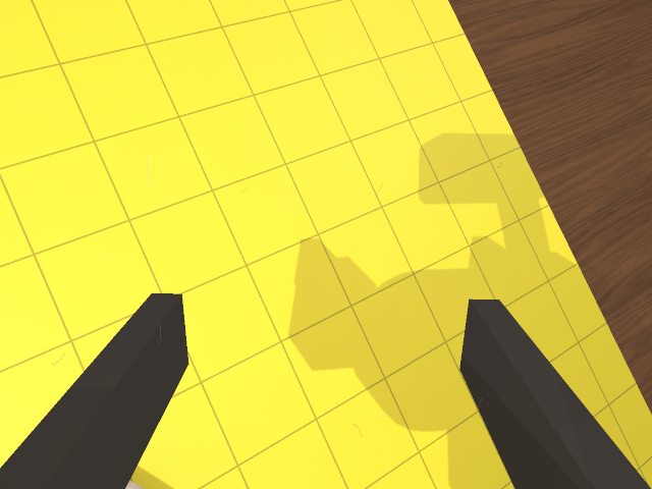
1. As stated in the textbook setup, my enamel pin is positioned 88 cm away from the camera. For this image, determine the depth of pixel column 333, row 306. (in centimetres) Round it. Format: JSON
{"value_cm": 22}
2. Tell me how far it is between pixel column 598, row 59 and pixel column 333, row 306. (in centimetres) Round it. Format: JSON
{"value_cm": 141}
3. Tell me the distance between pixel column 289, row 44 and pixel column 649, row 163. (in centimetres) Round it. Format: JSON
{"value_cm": 138}
